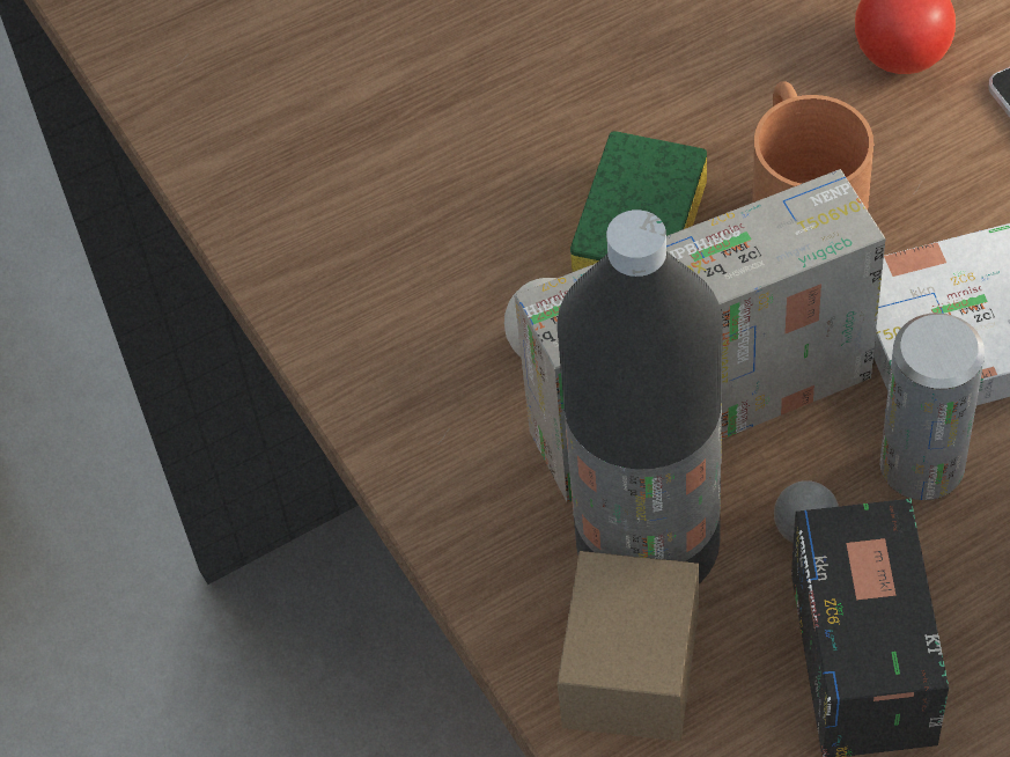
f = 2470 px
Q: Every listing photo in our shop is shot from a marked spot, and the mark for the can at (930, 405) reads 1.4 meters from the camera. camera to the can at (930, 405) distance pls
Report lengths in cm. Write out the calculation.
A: Depth = 140.0 cm (your figure)
Answer: 140.0 cm
